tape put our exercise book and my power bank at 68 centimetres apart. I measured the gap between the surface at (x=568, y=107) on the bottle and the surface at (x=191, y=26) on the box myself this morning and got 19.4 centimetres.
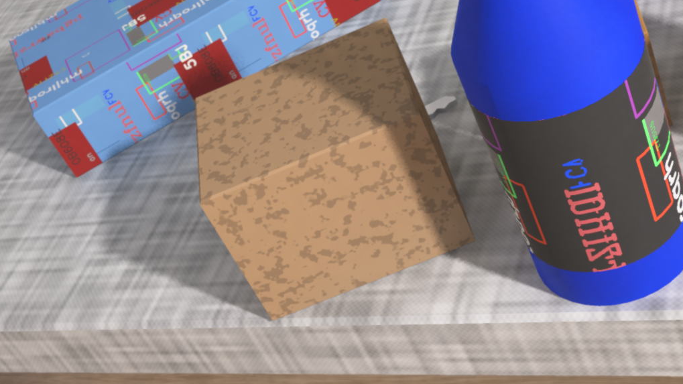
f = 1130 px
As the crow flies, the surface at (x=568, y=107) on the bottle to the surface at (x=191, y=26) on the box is 19.4 centimetres.
